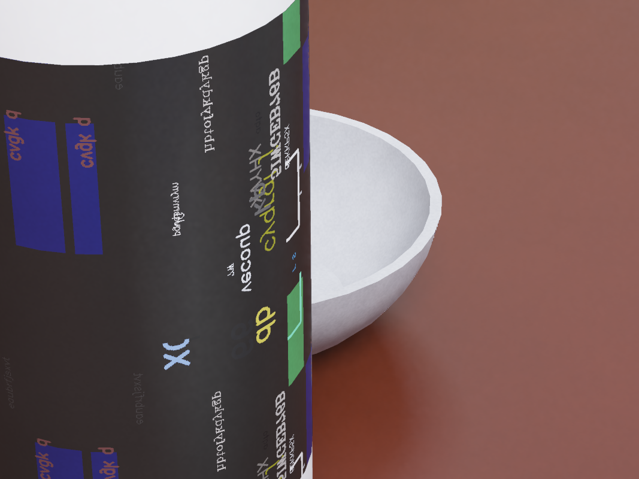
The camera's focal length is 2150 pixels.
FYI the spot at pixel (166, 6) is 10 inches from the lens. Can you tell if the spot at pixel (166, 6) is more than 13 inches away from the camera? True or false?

false

